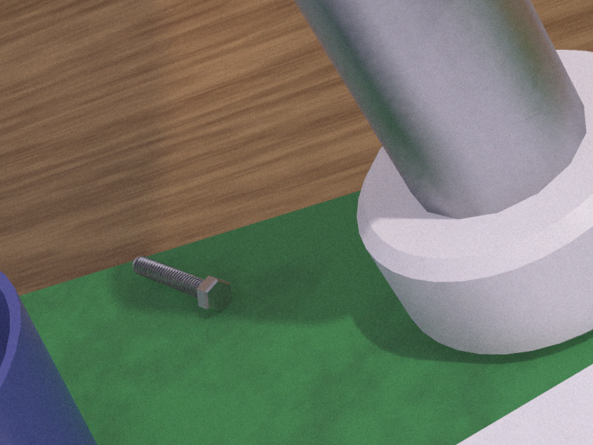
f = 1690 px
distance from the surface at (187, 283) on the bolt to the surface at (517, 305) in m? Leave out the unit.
0.126

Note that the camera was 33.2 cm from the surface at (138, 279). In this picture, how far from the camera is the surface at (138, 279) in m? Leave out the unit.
0.332

